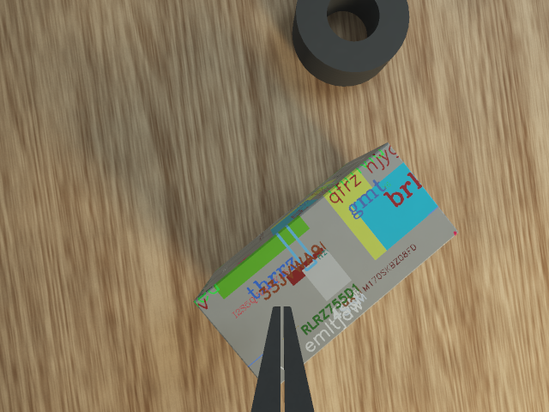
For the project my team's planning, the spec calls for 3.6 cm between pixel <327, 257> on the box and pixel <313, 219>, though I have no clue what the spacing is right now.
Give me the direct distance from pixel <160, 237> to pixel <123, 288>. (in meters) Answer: 0.04
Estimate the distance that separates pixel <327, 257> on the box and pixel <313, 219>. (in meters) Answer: 0.018
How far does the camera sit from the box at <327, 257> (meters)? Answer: 0.119
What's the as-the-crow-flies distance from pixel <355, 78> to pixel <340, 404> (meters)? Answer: 0.212
